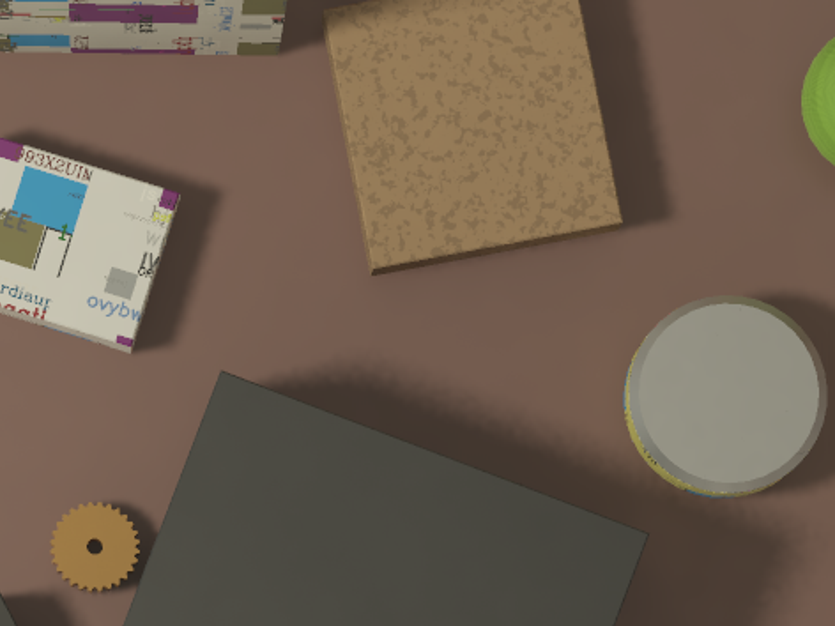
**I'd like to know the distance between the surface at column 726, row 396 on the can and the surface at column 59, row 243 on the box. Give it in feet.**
1 foot

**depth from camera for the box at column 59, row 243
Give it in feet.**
8.8 feet

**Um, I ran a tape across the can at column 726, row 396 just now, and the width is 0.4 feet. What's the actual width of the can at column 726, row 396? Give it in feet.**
0.4 feet

